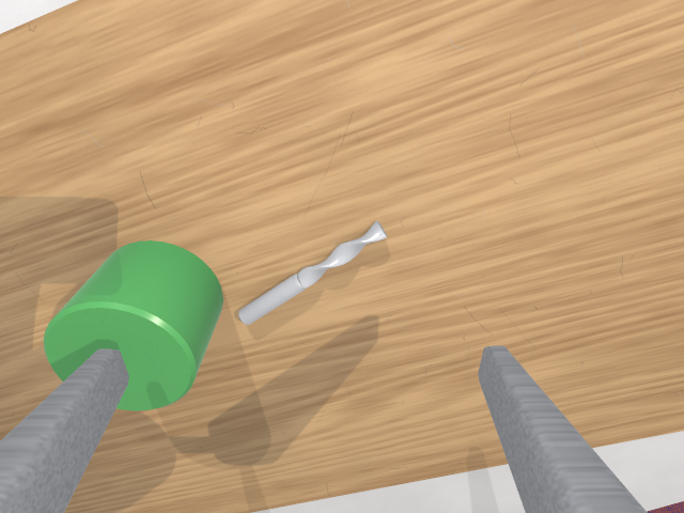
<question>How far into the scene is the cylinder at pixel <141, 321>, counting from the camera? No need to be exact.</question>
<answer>Depth: 13 cm.</answer>
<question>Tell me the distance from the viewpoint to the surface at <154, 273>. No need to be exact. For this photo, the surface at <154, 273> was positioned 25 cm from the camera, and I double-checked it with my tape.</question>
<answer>The camera is 25 cm from the surface at <154, 273>.</answer>
